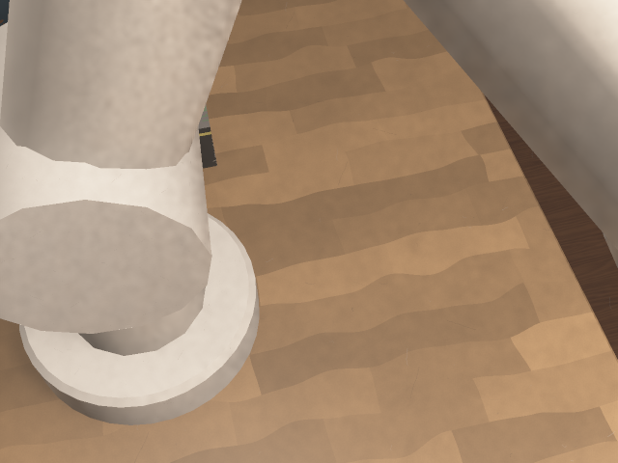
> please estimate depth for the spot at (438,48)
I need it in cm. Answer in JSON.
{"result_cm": 64.6}
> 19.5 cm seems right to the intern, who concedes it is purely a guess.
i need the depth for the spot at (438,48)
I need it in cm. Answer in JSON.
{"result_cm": 64.6}
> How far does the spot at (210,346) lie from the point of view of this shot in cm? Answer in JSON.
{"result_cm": 46.5}
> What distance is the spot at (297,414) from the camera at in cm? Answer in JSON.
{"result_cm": 47.8}
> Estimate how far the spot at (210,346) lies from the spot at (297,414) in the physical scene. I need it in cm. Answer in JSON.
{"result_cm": 6.6}
